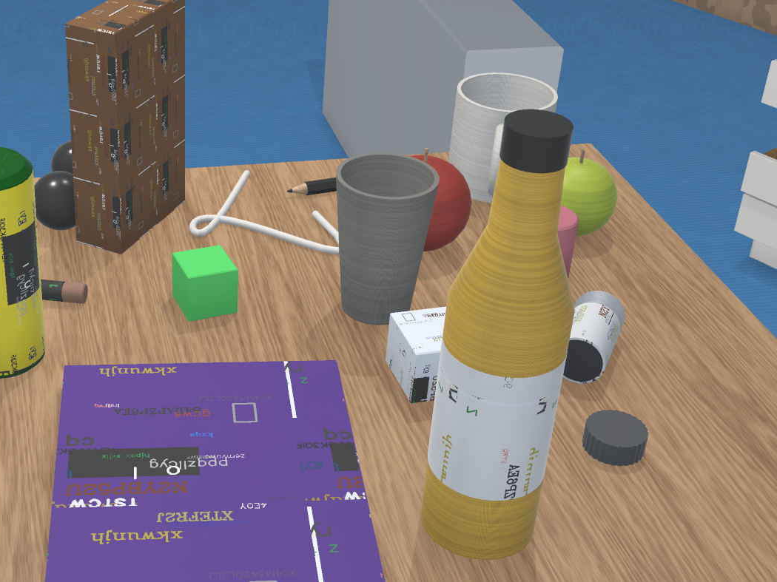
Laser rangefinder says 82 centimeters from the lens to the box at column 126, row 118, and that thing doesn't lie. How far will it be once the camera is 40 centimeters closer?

It works out to 42 centimeters.

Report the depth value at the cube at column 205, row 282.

The depth is 78 centimeters.

